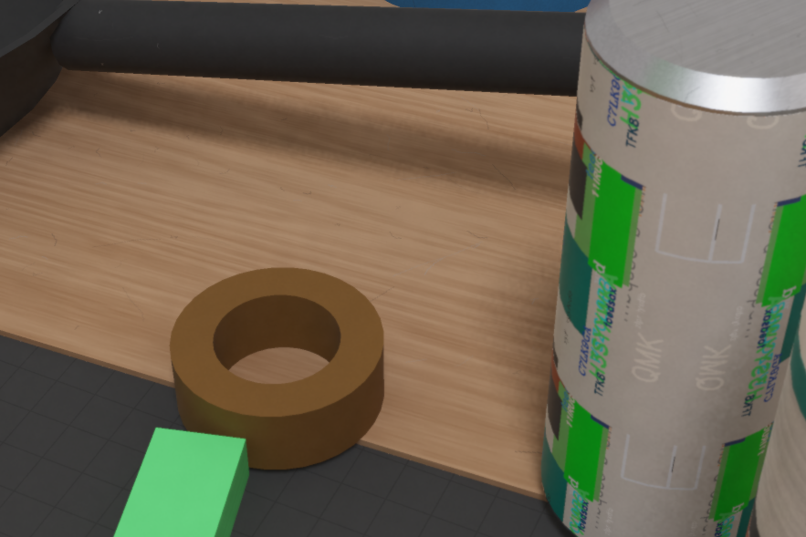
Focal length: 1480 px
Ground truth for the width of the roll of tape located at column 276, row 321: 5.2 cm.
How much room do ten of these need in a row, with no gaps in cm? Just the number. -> 52
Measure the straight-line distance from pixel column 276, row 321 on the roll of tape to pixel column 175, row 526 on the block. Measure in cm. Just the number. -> 7.2
